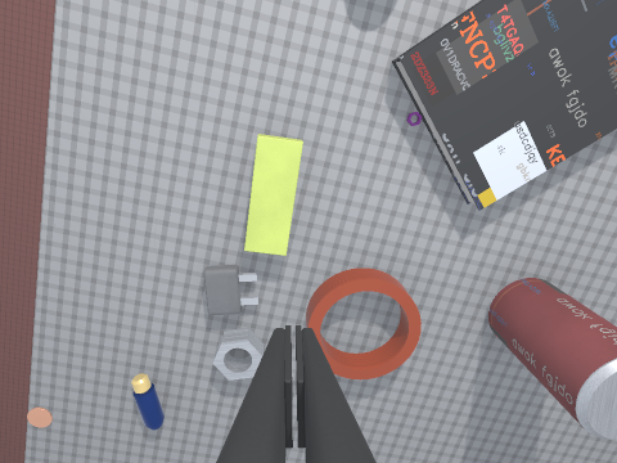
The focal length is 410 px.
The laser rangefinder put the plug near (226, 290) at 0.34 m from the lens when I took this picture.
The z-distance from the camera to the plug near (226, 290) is 0.34 m.
